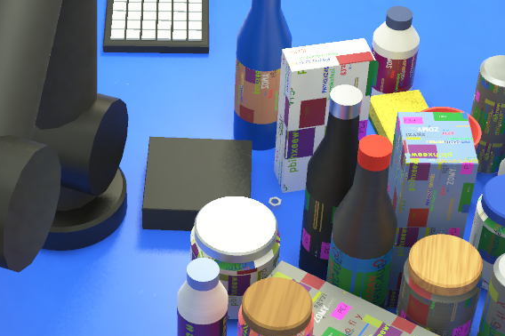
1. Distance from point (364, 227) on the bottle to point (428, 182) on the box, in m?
Around 0.07 m
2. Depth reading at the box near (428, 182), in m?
Around 1.25 m
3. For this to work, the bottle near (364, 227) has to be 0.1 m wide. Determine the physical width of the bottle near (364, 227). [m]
Around 0.06 m
